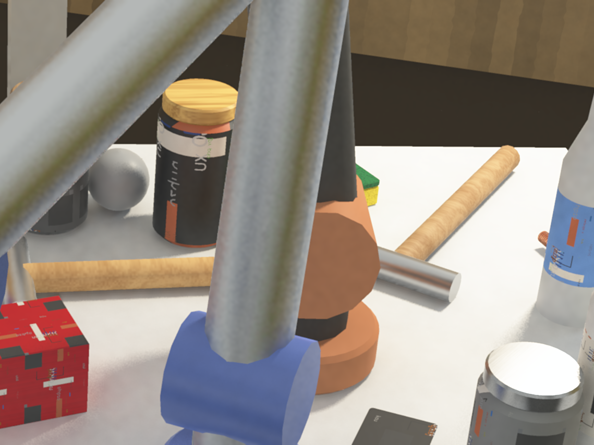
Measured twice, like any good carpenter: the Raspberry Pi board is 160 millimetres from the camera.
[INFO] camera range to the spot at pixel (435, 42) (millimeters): 3731
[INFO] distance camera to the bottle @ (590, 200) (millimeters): 1343
